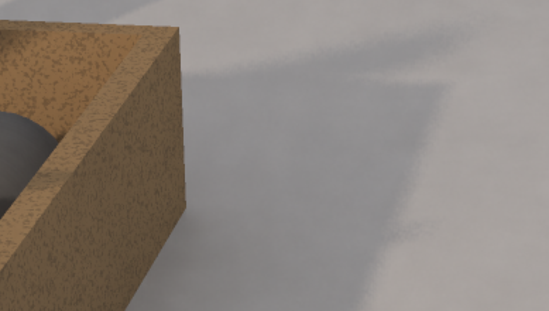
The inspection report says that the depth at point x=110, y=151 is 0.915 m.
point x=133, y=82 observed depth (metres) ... 0.952
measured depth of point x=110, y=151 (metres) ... 0.915
